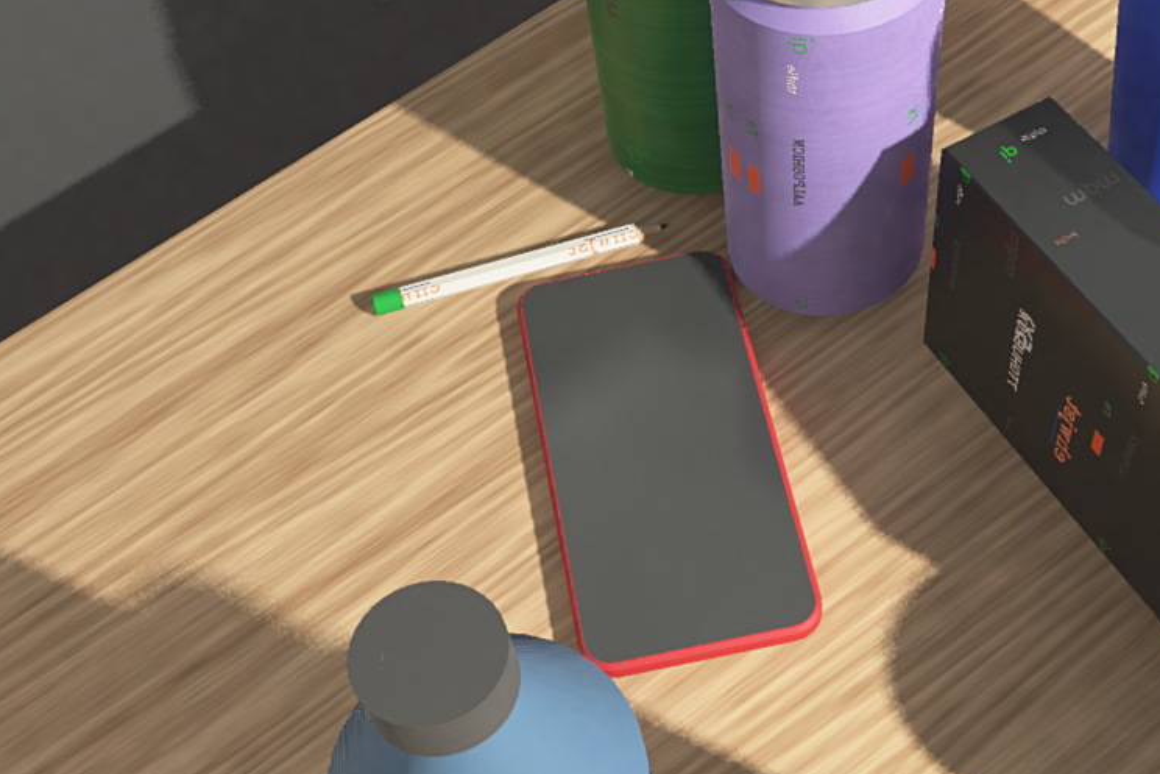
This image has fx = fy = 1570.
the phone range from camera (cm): 51.5
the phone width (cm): 7.6
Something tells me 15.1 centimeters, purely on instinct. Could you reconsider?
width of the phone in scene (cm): 7.6
